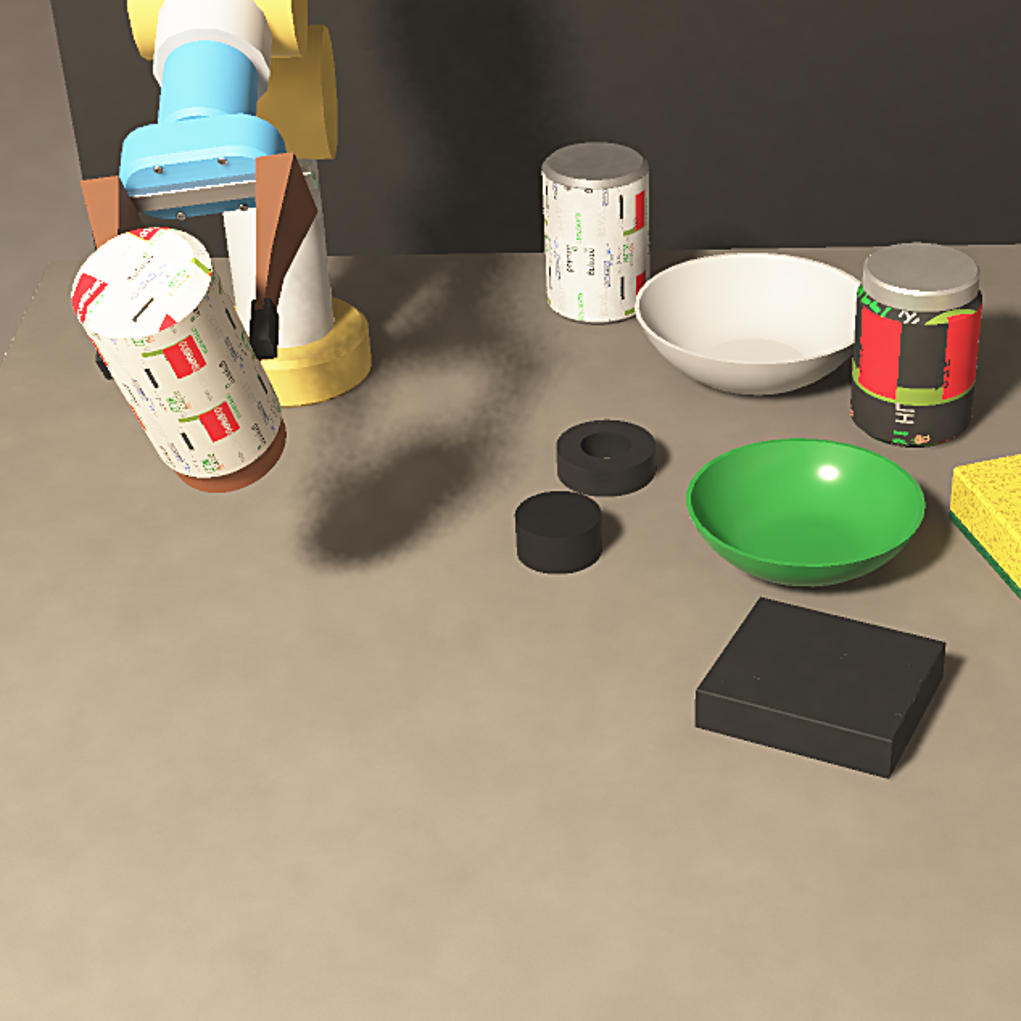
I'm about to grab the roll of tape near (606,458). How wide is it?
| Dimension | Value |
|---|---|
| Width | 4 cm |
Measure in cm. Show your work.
True size: about 4.0 cm, as given
No estimate is needed, so the answer is 4.0 cm.
